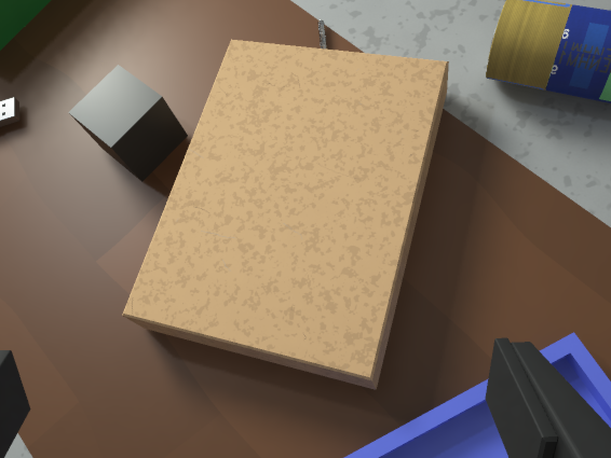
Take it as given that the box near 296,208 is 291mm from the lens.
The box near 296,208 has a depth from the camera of 291mm.
